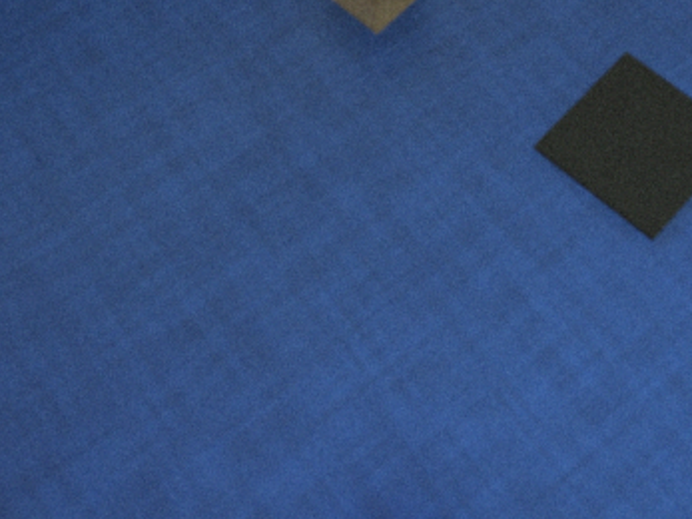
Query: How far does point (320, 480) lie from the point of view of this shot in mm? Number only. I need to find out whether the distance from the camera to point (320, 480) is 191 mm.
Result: 209
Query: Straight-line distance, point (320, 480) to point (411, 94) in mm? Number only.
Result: 136
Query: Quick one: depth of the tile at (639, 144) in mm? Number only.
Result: 233
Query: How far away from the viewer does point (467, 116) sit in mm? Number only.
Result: 247
